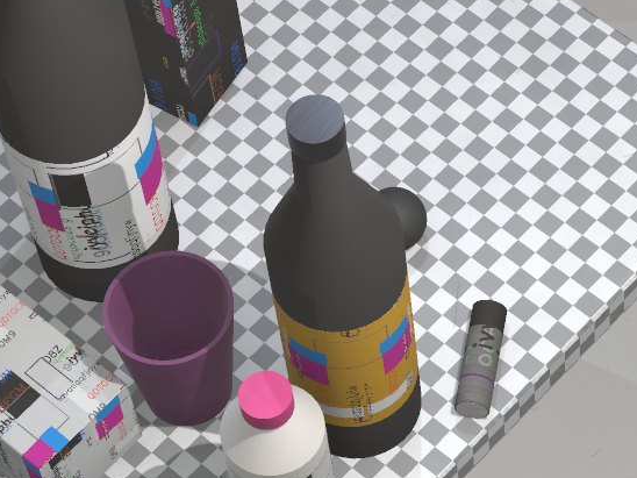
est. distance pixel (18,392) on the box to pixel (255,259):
0.19 metres
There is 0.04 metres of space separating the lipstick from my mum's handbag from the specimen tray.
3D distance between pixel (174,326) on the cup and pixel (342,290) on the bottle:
0.21 metres
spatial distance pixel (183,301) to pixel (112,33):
0.2 metres
